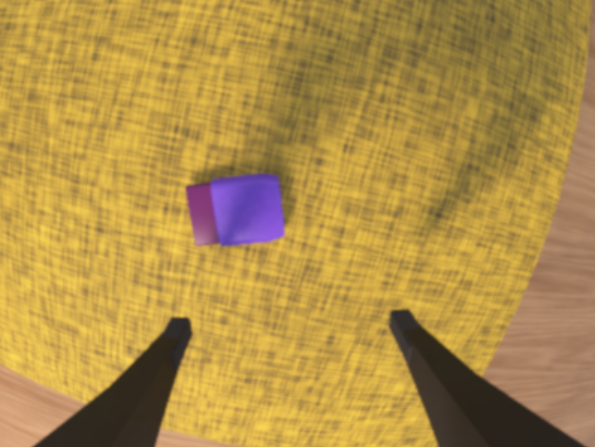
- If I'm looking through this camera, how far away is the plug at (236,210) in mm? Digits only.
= 134
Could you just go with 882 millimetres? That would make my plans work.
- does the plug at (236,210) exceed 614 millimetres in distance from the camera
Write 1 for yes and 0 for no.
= 0
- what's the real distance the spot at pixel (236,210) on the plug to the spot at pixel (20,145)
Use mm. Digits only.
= 112
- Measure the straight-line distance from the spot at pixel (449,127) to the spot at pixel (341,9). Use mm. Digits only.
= 67
